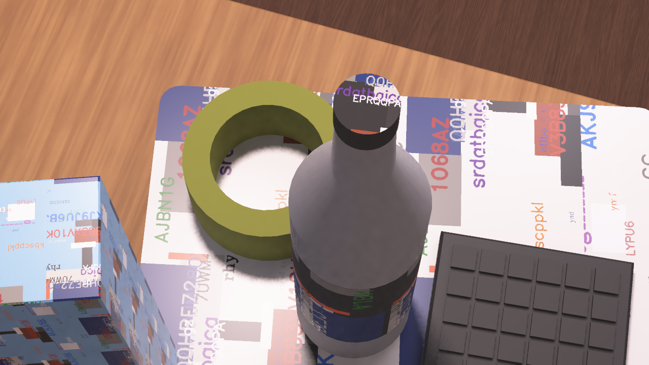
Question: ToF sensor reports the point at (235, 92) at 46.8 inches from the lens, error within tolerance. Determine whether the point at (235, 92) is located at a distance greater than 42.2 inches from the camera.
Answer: Yes

